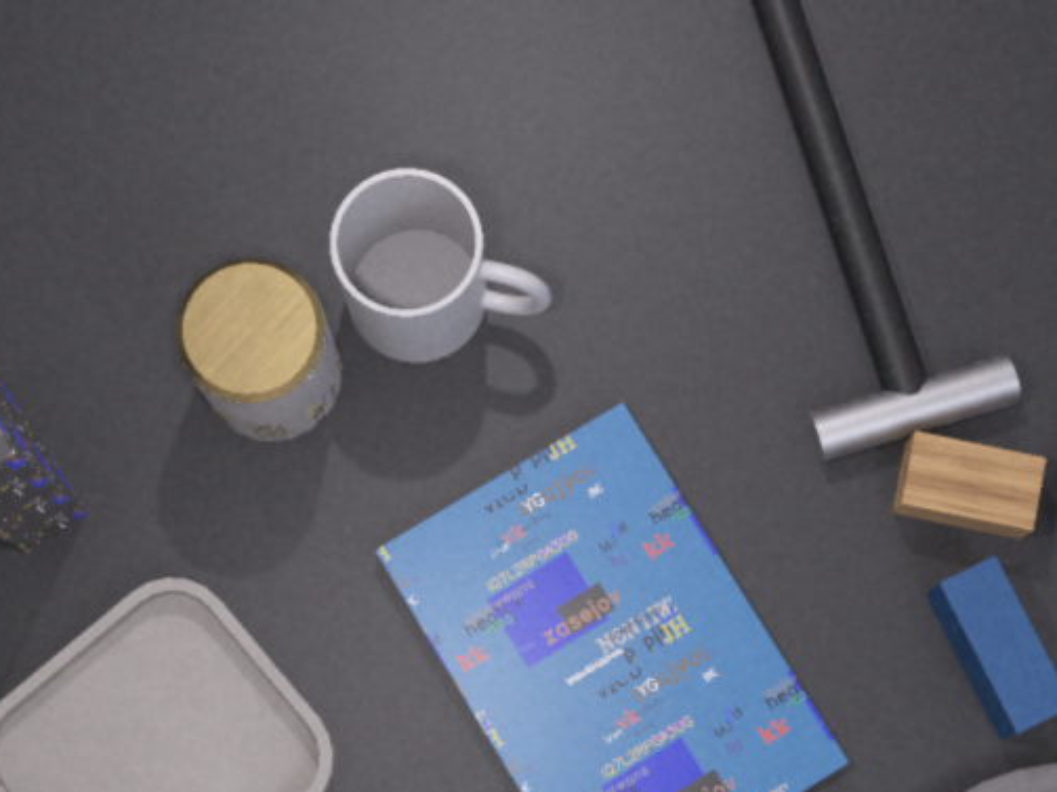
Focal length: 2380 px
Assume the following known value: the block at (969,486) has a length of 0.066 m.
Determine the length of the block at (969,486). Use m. 0.066 m
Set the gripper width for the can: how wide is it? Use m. 0.063 m
